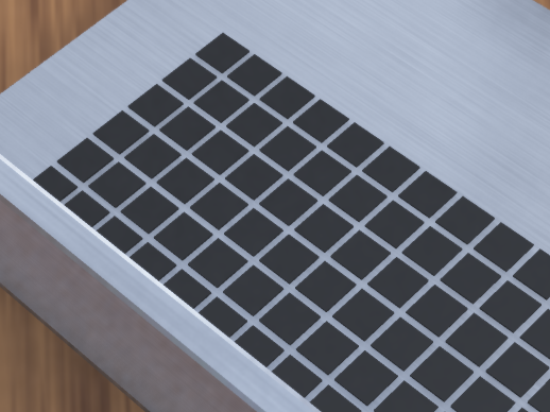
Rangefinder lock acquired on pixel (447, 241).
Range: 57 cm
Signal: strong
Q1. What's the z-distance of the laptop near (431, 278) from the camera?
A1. 56.2 cm

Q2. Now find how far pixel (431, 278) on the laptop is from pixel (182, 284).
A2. 8.9 cm

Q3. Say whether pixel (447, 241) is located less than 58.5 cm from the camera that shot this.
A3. yes

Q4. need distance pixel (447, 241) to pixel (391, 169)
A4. 3.9 cm

